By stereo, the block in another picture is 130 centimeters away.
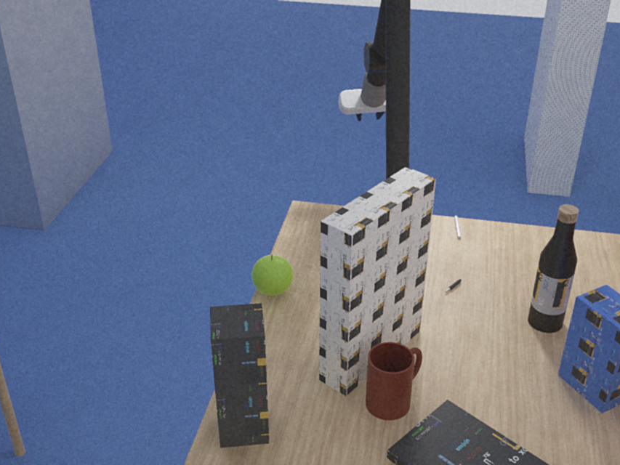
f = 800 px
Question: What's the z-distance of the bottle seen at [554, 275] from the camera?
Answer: 130.2 centimeters

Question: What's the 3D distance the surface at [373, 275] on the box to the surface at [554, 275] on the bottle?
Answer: 33.7 centimeters

